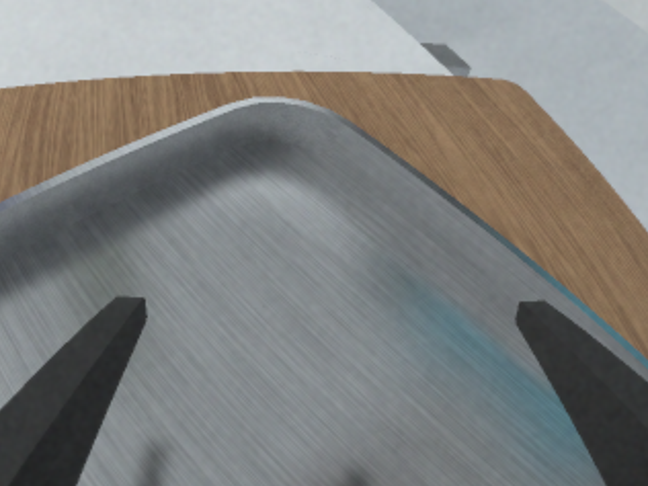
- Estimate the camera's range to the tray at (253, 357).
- about 169 millimetres
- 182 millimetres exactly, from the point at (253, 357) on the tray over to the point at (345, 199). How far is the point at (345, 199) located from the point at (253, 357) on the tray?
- 182 millimetres
